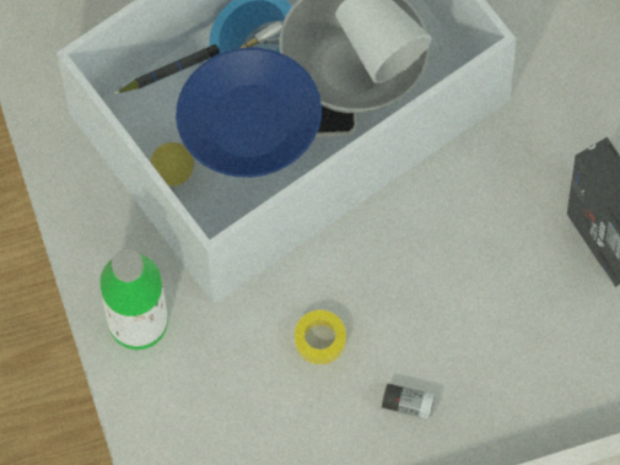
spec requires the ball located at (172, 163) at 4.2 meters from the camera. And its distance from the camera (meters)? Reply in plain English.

I'd estimate 3.96 meters.

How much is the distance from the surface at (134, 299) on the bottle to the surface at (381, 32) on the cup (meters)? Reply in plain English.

~0.37 meters

